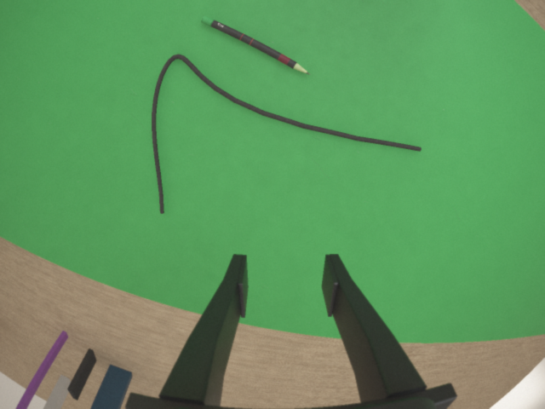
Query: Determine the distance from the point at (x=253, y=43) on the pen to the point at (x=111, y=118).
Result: The straight-line distance between the point at (x=253, y=43) on the pen and the point at (x=111, y=118) is 18.8 cm.
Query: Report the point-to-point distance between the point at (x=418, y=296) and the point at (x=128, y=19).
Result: The 3D distance between the point at (x=418, y=296) and the point at (x=128, y=19) comes to 57.2 cm.
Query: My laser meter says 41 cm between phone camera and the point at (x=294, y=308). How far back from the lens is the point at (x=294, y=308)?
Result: The point at (x=294, y=308) has a depth from the camera of 41 cm.
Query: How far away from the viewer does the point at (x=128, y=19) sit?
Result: Measured from the camera, the point at (x=128, y=19) is 24.2 cm away.
